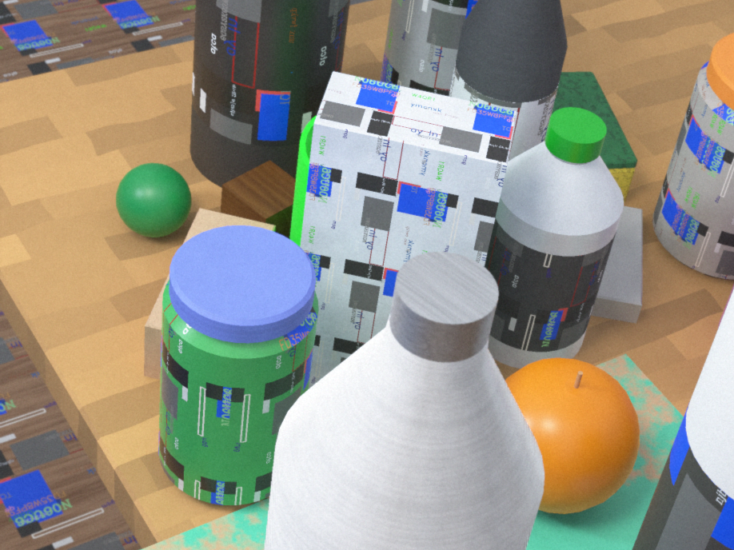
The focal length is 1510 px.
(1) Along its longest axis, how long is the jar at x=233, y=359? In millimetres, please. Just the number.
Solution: 142
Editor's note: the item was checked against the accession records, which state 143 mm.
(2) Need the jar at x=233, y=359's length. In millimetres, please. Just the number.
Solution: 143
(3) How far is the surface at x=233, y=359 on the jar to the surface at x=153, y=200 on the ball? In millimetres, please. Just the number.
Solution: 213
